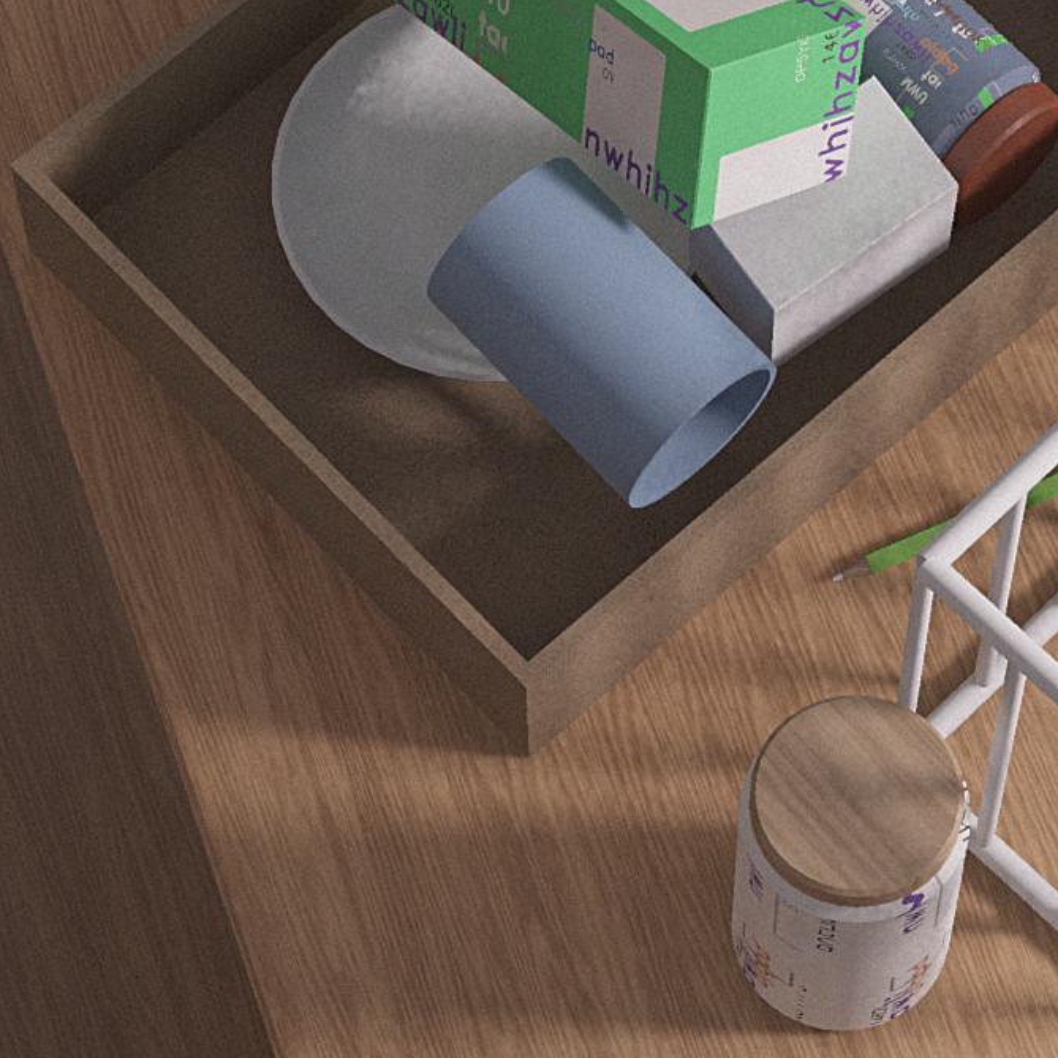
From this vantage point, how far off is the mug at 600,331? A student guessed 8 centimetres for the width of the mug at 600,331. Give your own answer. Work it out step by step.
Real span ≈ 7.4 cm
Edge pixels: (528, 400), (669, 261)
Span in the image = sqrt((669 - 528)^2 + (400 - 261)^2) = 198 px
Focal length ≈ 5190 px
Distance from the camera = focal length * real span / span in the image = 5190 * 7.4 / 198 = 194.0 cm
